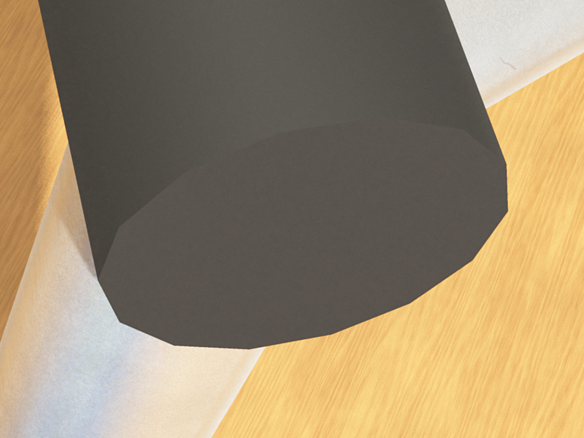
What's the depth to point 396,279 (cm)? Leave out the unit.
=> 35
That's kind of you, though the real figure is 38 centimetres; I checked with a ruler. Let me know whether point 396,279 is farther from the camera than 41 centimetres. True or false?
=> False.
